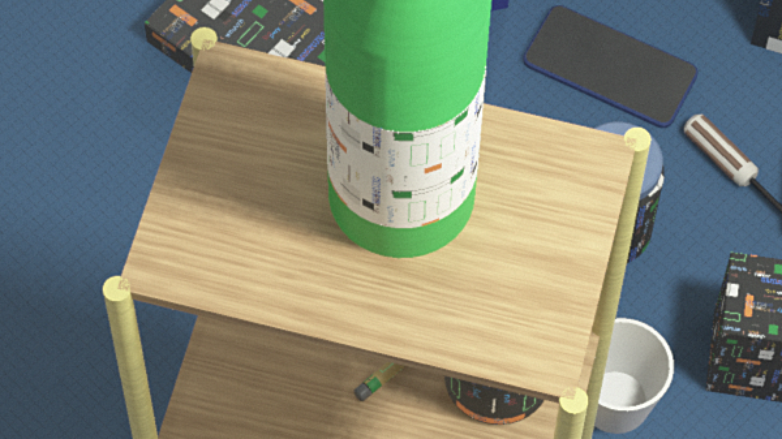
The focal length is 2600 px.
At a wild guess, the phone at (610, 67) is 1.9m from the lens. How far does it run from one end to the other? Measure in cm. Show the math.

Depth ≈ 223.6 cm
Opposite edges: (537, 32), (685, 100)
Size in pixels = sqrt((685 - 537)^2 + (100 - 32)^2) = 163 px
True size = depth * size in pixels / focal length = 223.6 * 163 / 2600 = 14.0 cm
